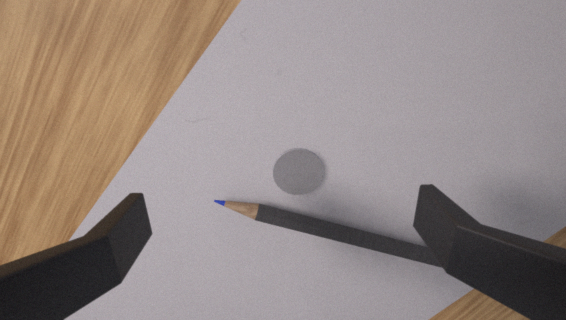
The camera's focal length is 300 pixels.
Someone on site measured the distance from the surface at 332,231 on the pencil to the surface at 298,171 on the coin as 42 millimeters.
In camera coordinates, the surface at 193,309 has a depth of 218 millimeters.
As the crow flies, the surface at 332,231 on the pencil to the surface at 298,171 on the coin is 42 millimeters.
